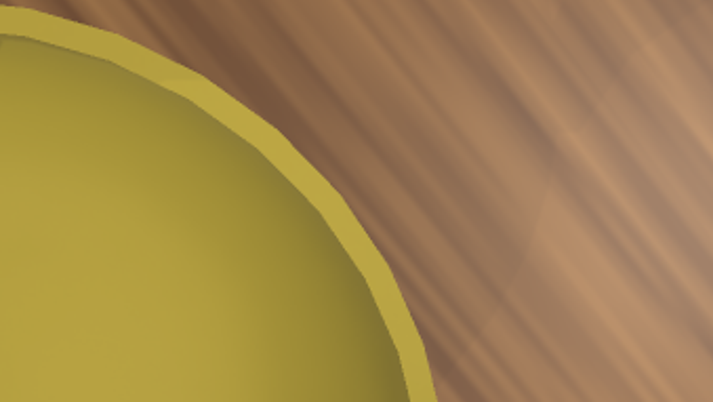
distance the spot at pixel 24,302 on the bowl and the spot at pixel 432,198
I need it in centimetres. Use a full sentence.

In the real scene, the spot at pixel 24,302 on the bowl and the spot at pixel 432,198 are separated by 5.9 centimeters, point to point.

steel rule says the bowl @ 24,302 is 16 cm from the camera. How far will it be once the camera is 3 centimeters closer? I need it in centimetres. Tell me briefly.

It works out to 13 centimeters.

